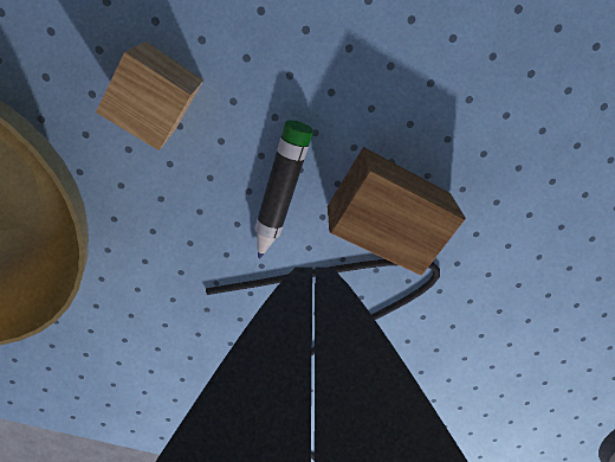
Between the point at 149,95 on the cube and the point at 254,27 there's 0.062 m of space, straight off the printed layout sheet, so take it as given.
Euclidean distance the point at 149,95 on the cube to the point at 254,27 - 0.062 m.
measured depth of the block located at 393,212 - 0.252 m.
